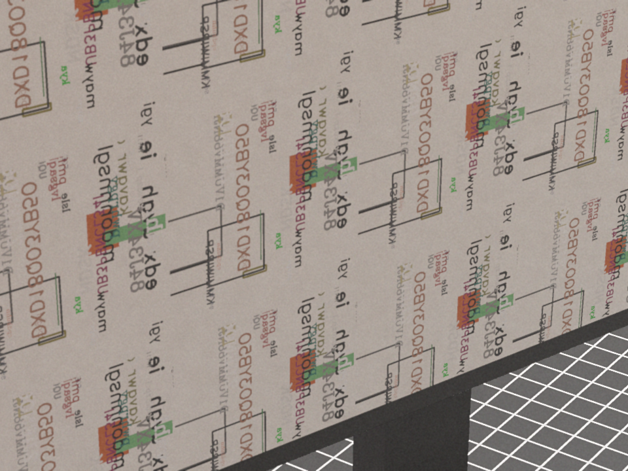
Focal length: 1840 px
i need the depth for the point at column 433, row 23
80.1 cm
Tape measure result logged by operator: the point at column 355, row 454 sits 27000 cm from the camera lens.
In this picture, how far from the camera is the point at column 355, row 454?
About 92.2 cm, going by the photo. Is 27000 cm a typo?
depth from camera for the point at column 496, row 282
88.8 cm
